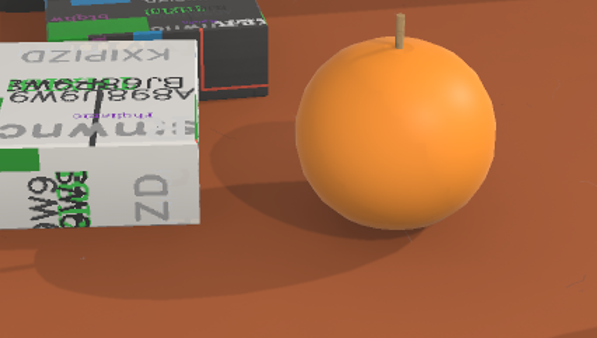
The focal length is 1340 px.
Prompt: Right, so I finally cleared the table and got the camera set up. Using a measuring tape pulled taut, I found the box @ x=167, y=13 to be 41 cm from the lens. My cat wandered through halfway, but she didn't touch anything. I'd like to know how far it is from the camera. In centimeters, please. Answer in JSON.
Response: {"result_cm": 41}

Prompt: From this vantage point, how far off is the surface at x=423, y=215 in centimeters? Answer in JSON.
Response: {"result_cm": 32.7}

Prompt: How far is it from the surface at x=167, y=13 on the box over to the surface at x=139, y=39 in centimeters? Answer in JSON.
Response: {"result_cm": 1.7}

